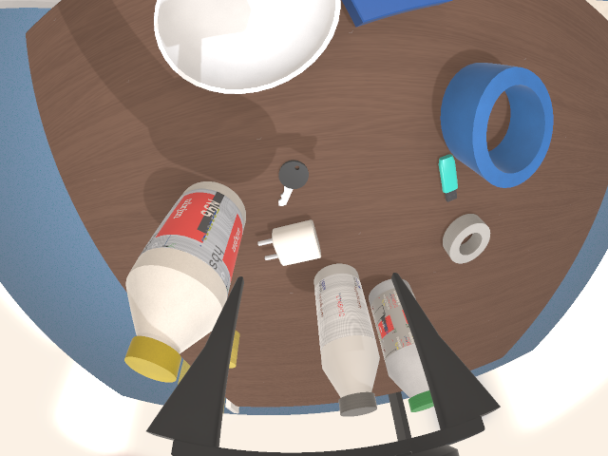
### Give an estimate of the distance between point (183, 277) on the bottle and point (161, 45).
14.8cm

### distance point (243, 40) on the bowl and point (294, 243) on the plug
Around 17.1cm.

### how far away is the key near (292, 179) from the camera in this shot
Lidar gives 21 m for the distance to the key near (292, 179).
21 m can't be right. It looks like about 21cm.

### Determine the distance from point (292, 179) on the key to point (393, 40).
Roughly 14.2cm.

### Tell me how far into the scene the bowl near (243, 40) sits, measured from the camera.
That's 14.3cm.

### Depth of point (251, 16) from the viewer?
Approximately 13.3cm.

